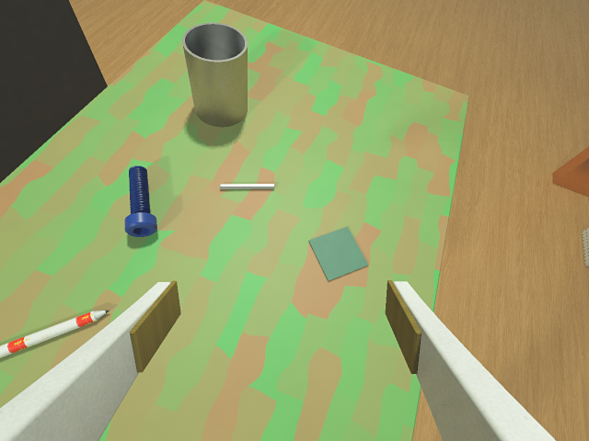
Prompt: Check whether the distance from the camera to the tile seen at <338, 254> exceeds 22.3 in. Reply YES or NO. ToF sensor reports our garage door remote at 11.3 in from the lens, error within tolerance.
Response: NO

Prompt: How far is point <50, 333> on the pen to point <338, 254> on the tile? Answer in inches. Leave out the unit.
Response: 11.3

